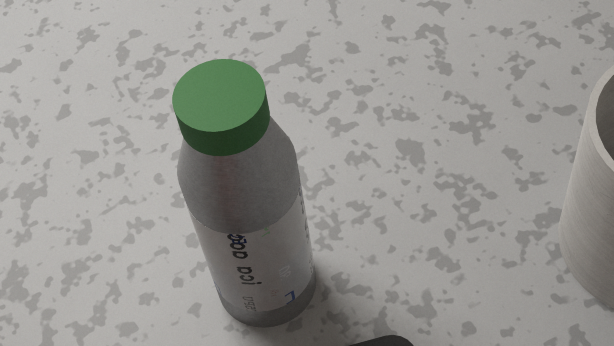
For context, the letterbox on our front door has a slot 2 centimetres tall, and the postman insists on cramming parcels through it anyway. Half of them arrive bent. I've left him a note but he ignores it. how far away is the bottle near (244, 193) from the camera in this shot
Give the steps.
Physical size ≈ 4.1 cm
Edge pixels: (188, 211), (299, 174)
Apparent size = √((299 − 188)² + (211 − 174)²) = 117 px
Focal length ≈ 940 px
Depth = focal length × physical size ÷ apparent size = 940 × 4.1 ÷ 117 = 32.9 cm
